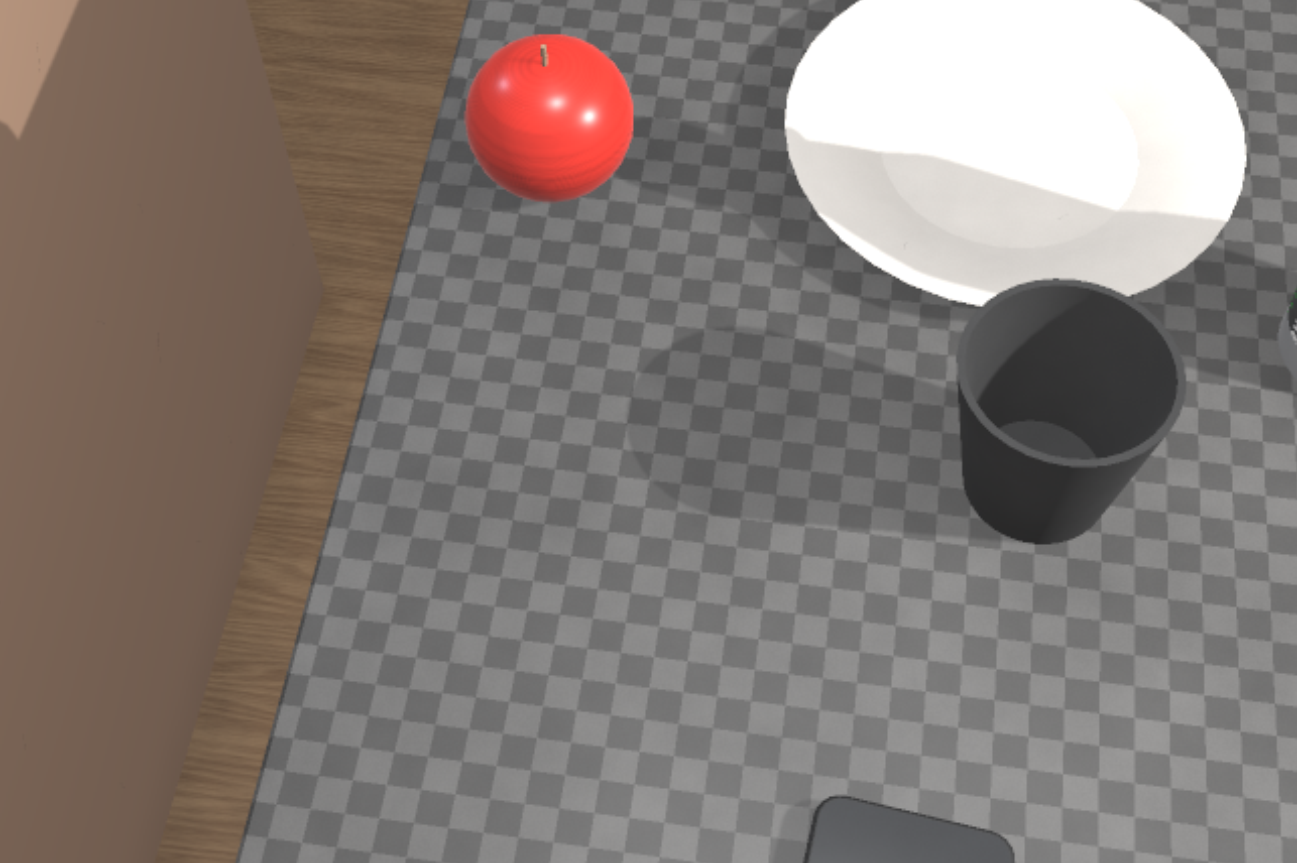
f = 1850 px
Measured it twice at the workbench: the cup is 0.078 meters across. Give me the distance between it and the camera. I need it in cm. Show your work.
Physical size = 7.8 cm (given)
Edges: (962, 332), (1135, 471)
Size in the image = √((1135 − 962)² + (471 − 332)²) = 222 px
Distance from the camera = focal length × physical size ÷ size in the image = 1850 × 7.8 ÷ 222 = 65.0 cm
